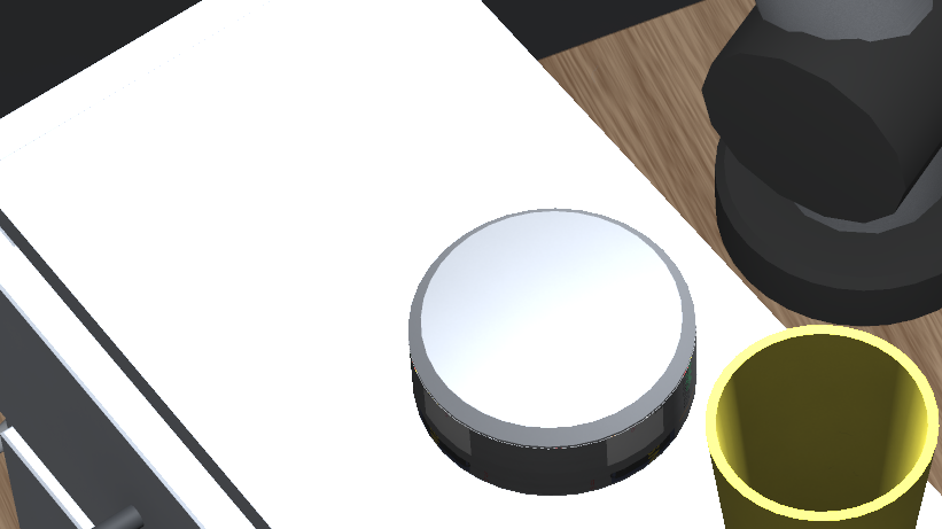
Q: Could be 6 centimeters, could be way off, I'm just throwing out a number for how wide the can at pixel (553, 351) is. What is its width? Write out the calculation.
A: Depth ~ 160.8 cm
Edges: (411, 361), (696, 342)
Size in the image = sqrt((696 - 411)**2 + (361 - 342)**2) = 286 px
Focal length ~ 5480 px
Actual size = depth * size in the image / focal length = 160.8 * 286 / 5480 = 8.4 cm
